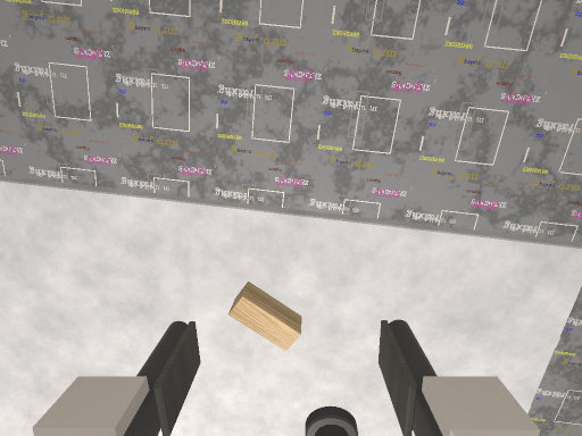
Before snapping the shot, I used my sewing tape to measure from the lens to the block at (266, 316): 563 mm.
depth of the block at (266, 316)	563 mm
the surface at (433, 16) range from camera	1365 mm
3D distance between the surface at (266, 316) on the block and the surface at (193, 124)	1282 mm
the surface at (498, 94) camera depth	1440 mm
